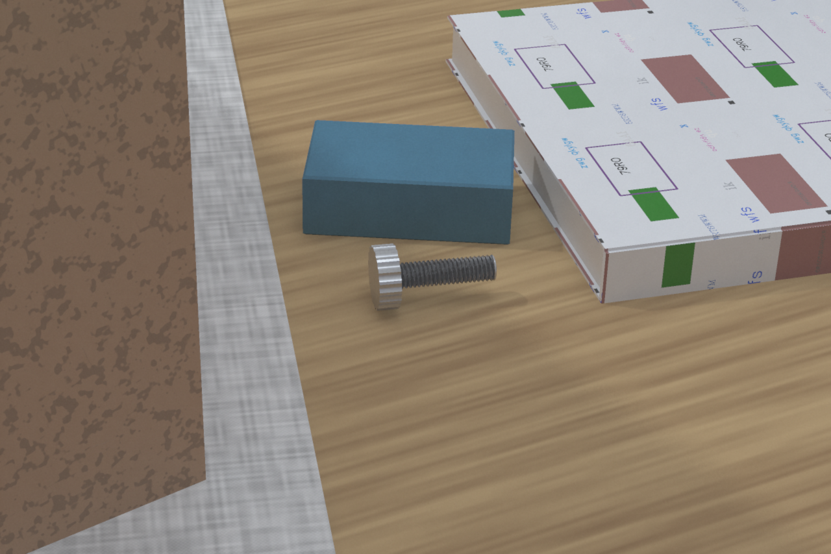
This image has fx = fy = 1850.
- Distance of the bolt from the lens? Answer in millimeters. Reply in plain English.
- Seen from the camera, the bolt lies at a depth of 538 mm.
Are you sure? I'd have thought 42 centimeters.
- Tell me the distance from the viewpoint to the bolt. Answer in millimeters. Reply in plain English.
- The range from the camera to the bolt is 538 mm.
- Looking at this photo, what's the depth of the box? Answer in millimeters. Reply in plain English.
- The distance between the lens and the box is 565 mm.
